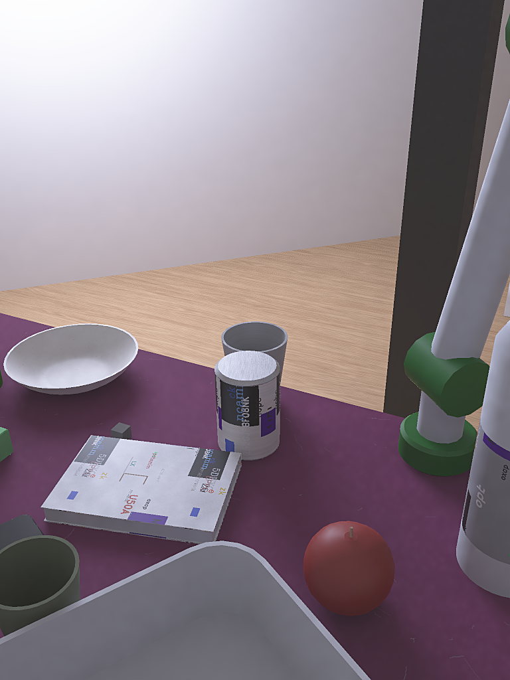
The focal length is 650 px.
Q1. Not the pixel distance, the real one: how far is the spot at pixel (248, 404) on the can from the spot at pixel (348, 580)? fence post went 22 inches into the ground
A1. 9.3 inches

